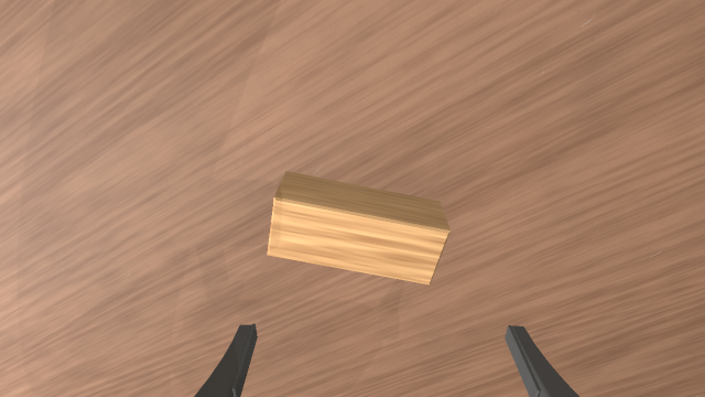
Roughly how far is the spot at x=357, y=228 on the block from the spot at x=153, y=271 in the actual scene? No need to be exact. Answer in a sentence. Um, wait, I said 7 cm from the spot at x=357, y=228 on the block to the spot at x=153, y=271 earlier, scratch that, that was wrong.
The distance is about 16 cm.

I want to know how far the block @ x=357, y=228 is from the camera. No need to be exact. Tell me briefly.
Approximately 20 cm.

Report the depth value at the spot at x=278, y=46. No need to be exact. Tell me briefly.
Depth: 20 cm.

